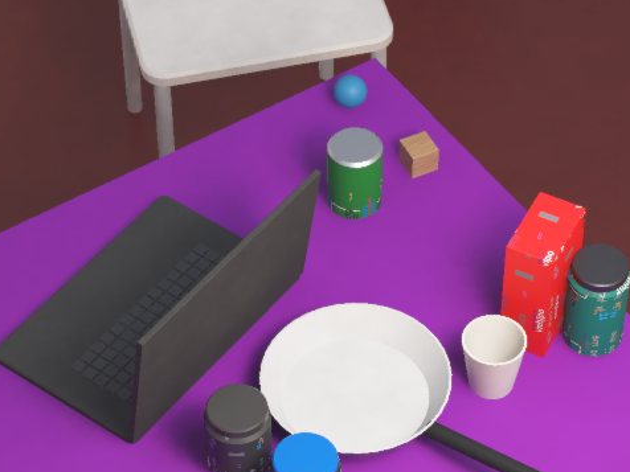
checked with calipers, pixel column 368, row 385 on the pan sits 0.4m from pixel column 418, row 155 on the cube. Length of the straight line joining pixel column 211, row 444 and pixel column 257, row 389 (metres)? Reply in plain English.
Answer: 0.1m
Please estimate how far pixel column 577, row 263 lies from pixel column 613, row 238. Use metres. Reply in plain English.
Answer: I get 1.5m.
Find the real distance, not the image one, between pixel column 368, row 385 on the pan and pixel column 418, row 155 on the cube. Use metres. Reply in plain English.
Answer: The stated value is 0.4m.
